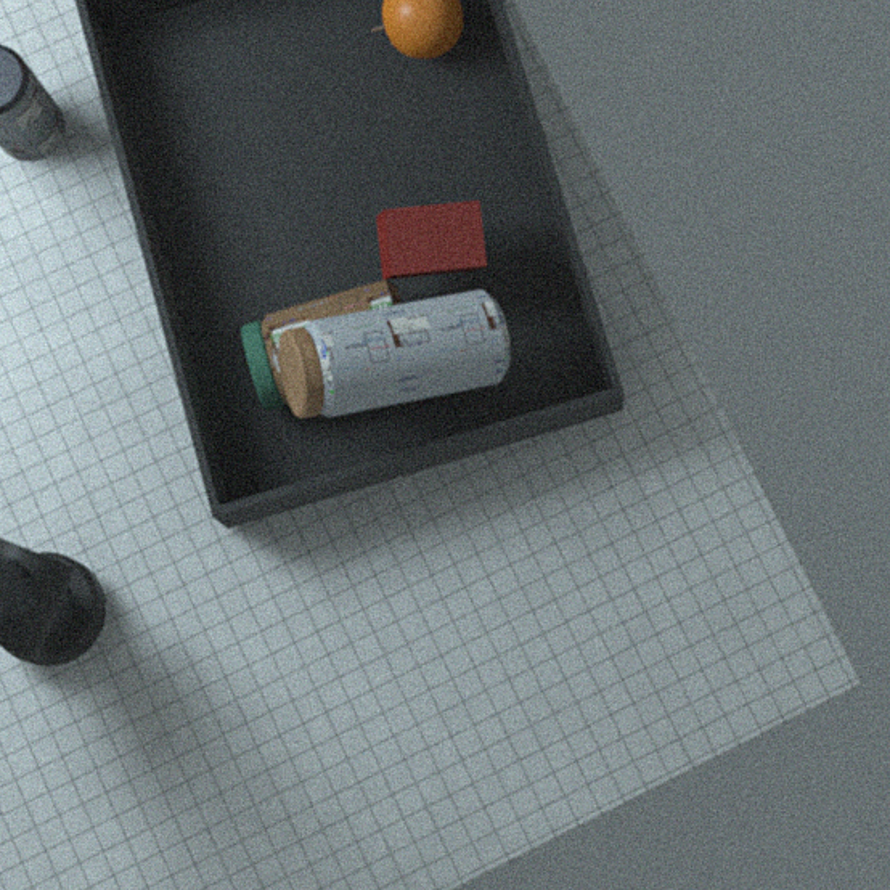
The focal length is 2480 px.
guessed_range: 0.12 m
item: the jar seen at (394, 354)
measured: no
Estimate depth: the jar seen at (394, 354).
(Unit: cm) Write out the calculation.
True size ≈ 6.5 cm
Endpoints: (385, 307), (403, 400)
Size in the image = √((403 - 385)² + (400 - 307)²) = 95 px
Depth = focal length × true size / size in the image = 2480 × 6.5 / 95 = 169.7 cm
